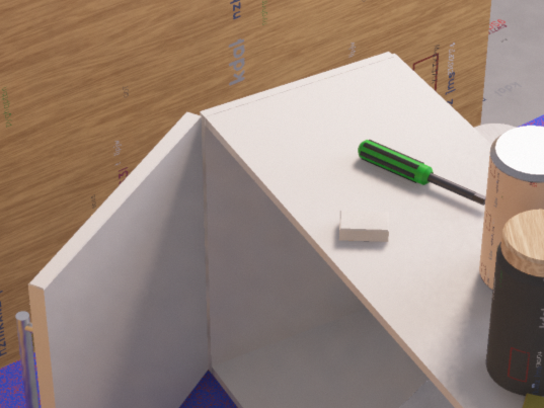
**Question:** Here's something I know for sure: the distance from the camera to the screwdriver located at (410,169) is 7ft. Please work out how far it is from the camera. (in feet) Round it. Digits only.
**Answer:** 7

